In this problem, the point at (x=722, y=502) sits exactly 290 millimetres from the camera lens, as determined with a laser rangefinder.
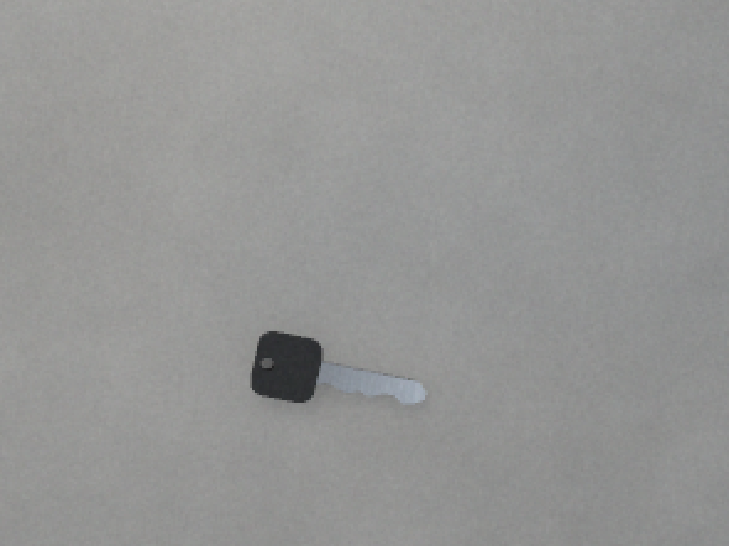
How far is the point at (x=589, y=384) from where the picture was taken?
277 millimetres.
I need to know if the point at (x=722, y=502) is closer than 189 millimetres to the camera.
No
